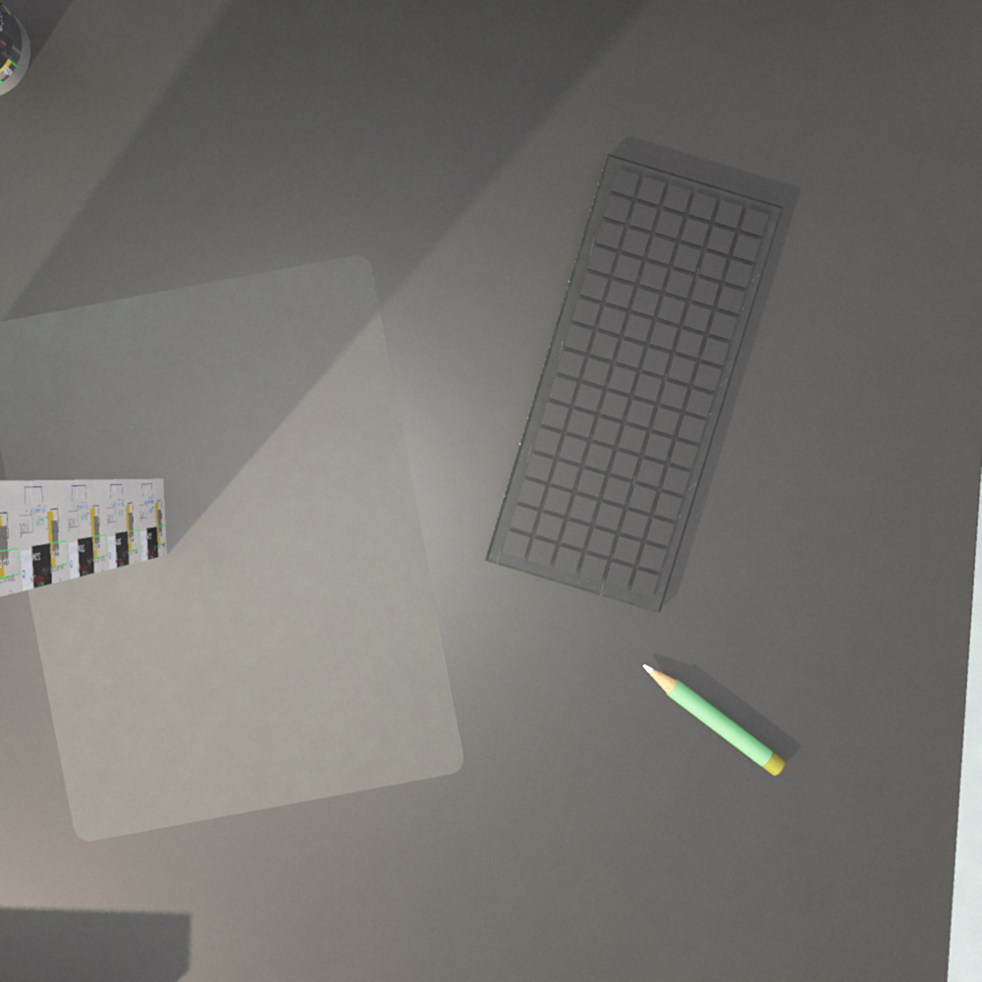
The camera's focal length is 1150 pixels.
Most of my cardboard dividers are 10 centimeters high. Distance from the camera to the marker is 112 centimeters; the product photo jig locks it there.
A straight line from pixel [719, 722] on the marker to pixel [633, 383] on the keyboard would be 34 centimeters long.
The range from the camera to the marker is 112 centimeters.
